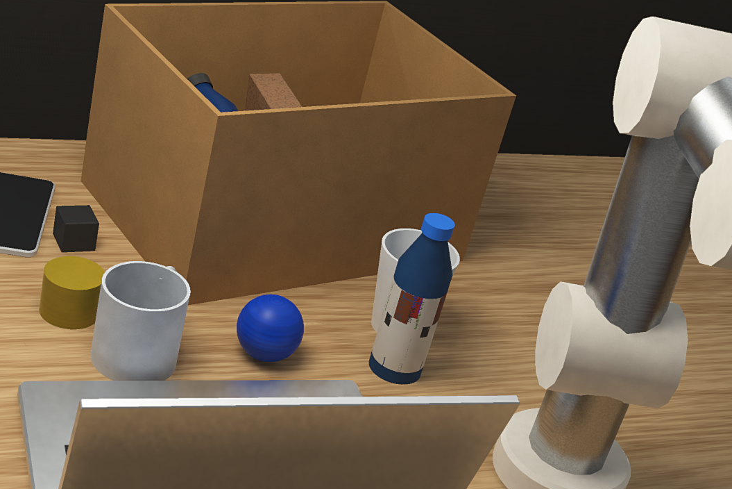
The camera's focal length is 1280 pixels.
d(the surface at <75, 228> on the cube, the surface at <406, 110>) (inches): 15
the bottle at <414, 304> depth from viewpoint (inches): 49
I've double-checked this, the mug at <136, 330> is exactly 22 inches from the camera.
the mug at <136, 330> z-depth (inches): 22
